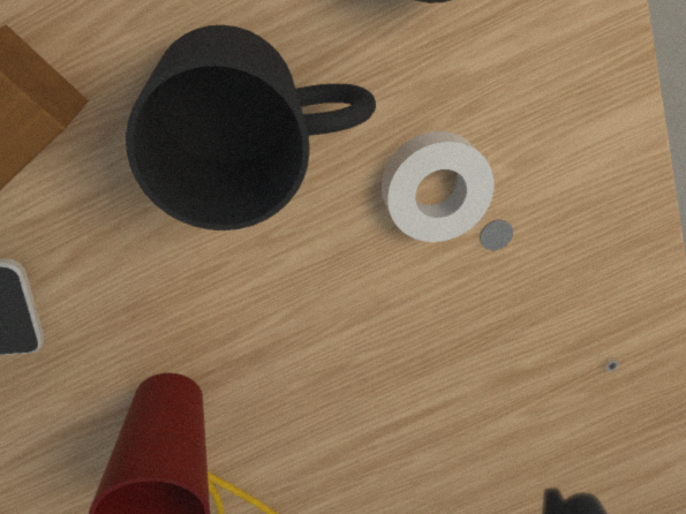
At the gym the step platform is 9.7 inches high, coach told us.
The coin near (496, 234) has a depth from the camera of 15.5 inches.
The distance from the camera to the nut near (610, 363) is 18.4 inches.
